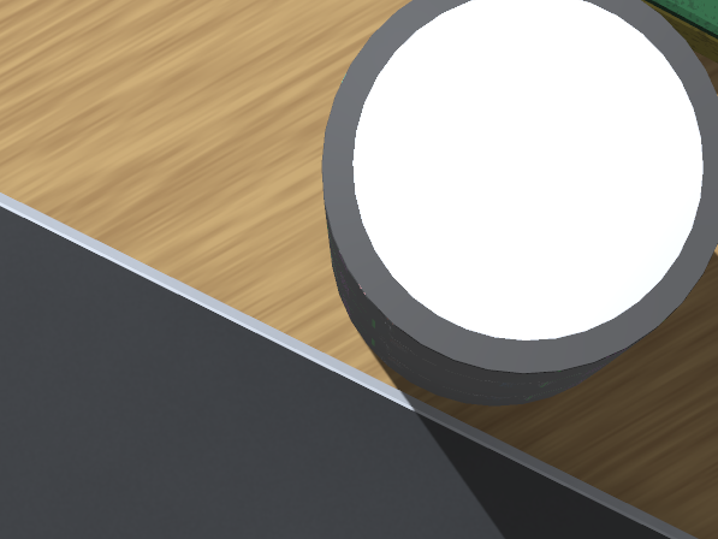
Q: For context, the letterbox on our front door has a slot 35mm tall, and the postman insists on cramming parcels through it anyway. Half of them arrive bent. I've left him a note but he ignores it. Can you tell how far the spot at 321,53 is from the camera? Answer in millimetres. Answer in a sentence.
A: The depth is 657mm.
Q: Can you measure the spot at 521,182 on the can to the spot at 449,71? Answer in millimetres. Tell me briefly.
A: ~17mm
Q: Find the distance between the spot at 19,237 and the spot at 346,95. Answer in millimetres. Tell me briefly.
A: Approximately 134mm.
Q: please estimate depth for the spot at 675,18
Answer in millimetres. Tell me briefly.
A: Somewhere near 635mm.
